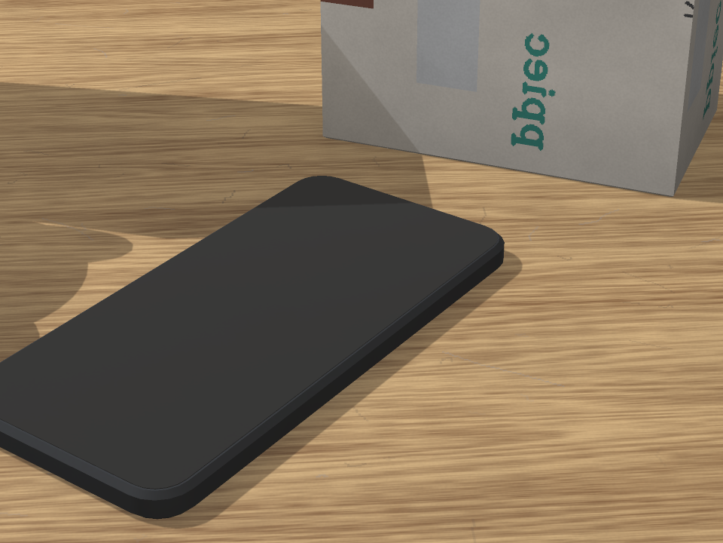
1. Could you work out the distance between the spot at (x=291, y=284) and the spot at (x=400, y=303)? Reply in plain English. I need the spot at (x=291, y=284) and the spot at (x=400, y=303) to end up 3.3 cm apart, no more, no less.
The segment joining the spot at (x=291, y=284) and the spot at (x=400, y=303) has a length of 3.1 cm.
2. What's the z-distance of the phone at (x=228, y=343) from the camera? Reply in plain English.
The range from the camera to the phone at (x=228, y=343) is 40 cm.
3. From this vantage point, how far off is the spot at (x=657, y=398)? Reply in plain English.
Seen from the camera, the spot at (x=657, y=398) lies at a depth of 39.3 cm.
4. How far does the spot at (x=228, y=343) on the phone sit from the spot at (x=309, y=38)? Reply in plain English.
From the spot at (x=228, y=343) on the phone to the spot at (x=309, y=38) it is 22.5 cm.
